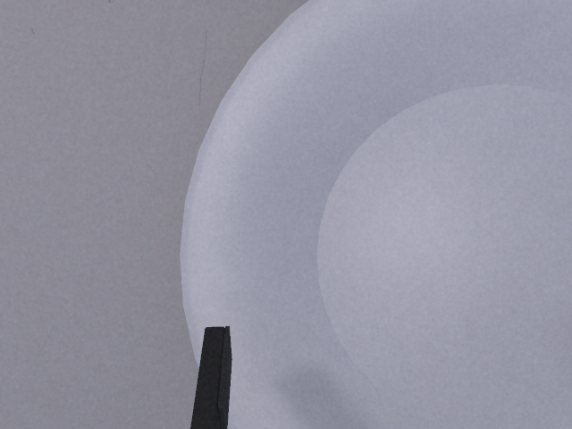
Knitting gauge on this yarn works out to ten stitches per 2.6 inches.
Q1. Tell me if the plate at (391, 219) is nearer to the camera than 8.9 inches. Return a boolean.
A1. True

